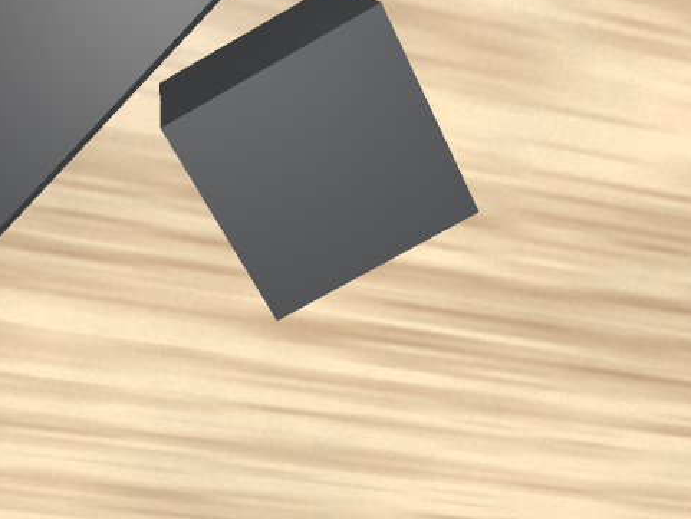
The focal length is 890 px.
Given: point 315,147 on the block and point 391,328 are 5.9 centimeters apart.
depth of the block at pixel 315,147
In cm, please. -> It's 12.1 centimeters away.
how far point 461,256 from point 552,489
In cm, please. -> Straight line: 5.9 centimeters.
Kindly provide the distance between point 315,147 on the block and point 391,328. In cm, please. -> No need to estimate: it's 5.9 centimeters.
